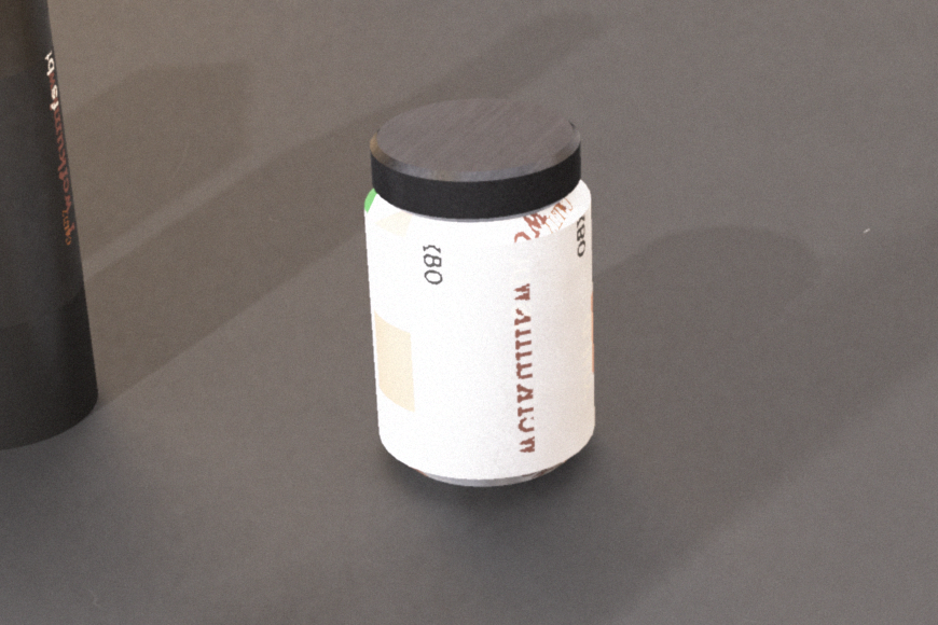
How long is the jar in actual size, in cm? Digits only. 11
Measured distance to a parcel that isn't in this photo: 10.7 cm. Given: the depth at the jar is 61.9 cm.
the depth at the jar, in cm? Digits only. 61.9
